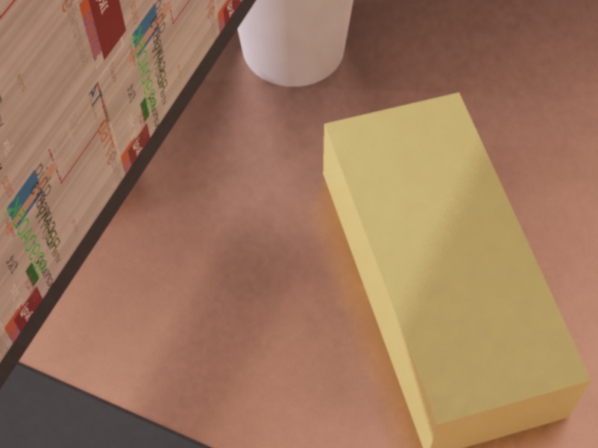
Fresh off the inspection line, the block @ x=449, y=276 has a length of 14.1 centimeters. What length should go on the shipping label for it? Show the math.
Actual size = 14.1 cm (from the question)
So the length is 14.1 cm.
